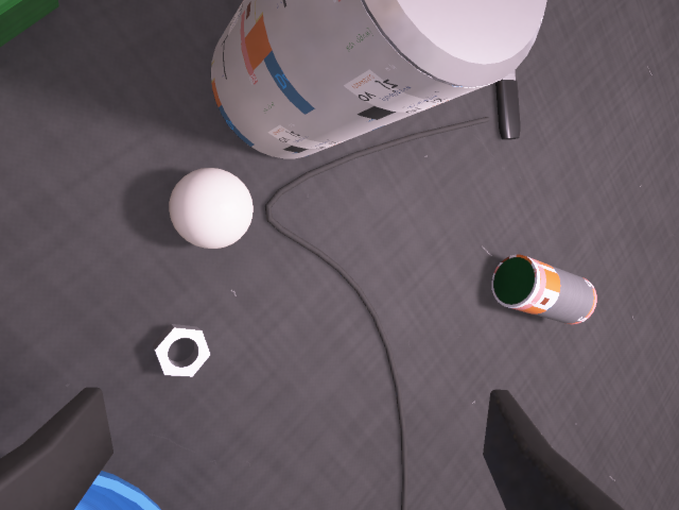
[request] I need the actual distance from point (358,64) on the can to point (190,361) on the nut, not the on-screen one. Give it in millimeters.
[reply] 139
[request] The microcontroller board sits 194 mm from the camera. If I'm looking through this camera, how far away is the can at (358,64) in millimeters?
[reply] 110
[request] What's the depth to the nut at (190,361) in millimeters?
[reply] 187
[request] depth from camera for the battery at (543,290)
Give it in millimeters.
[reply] 257
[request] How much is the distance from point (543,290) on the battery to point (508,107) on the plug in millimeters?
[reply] 115
